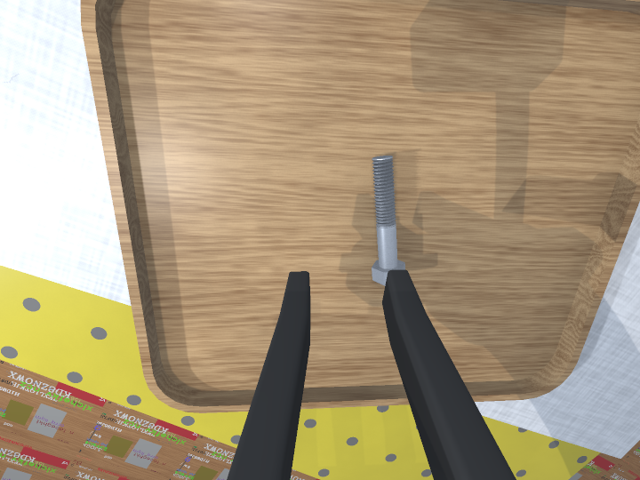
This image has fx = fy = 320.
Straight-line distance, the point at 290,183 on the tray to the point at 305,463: 0.241 meters.
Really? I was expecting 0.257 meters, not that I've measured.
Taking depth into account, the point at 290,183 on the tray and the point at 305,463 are 0.241 meters apart.
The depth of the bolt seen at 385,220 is 0.186 meters.
